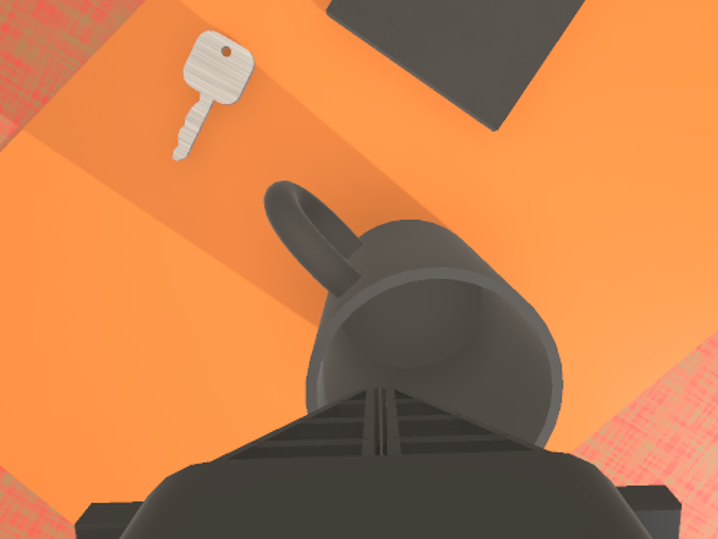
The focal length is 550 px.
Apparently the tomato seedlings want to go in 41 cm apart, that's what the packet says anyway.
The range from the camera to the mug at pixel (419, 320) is 24 cm.
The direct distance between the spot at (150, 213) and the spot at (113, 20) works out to 8 cm.
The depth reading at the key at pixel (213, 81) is 22 cm.
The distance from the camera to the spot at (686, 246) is 23 cm.
